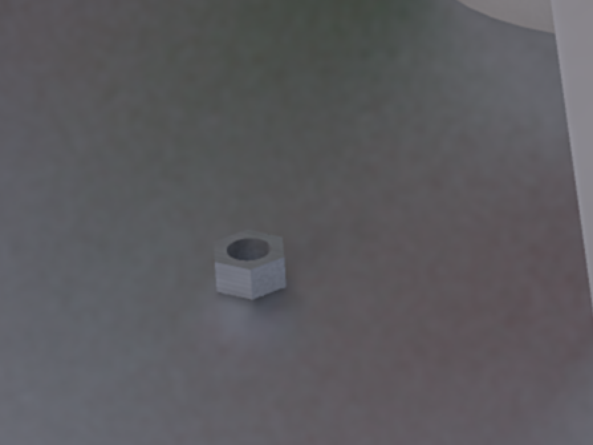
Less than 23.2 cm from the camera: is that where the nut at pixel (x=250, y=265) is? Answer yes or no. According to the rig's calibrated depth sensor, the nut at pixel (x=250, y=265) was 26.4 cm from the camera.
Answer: No
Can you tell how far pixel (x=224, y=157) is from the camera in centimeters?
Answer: 30.3 cm
